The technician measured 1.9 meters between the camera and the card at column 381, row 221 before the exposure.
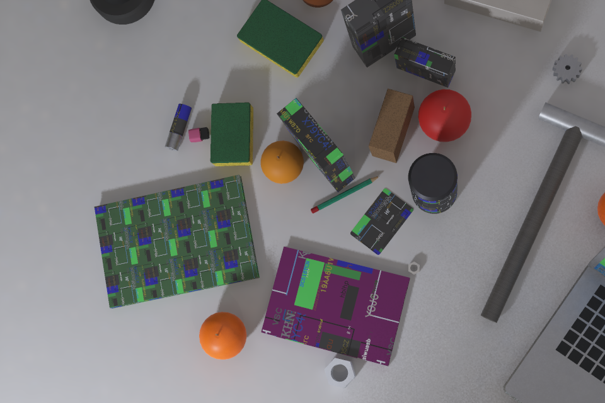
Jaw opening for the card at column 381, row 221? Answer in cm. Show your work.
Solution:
Distance ≈ 190.0 cm (as stated)
Opposite edges: (367, 210), (396, 232)
Apparent size = √((396 − 367)² + (232 − 210)²) = 36 px
Focal length ≈ 1000 px
Real size = distance × apparent size ÷ focal length = 190.0 × 36 ÷ 1000 = 6.8 cm
